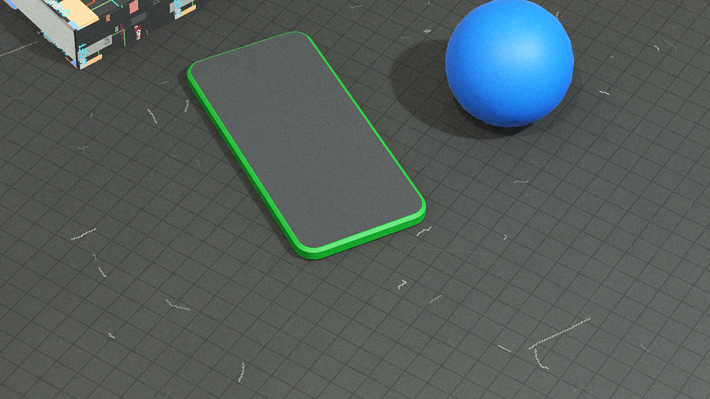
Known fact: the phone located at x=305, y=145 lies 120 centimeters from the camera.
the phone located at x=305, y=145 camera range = 120 centimeters
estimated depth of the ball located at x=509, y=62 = 117.7 centimeters
